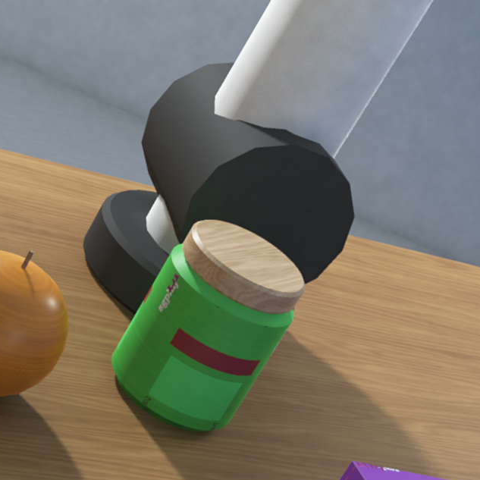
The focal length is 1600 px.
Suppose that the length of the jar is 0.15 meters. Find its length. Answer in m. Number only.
0.15

